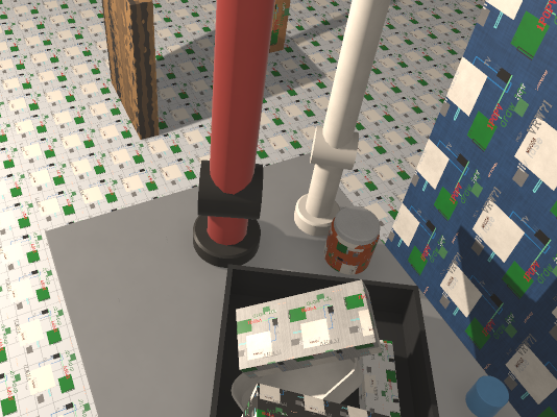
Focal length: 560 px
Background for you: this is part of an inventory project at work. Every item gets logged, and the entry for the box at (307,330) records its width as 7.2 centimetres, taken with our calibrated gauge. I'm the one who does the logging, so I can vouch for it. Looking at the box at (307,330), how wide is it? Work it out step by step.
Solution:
True span = 7.2 cm (given)
So the width is 7.2 cm.
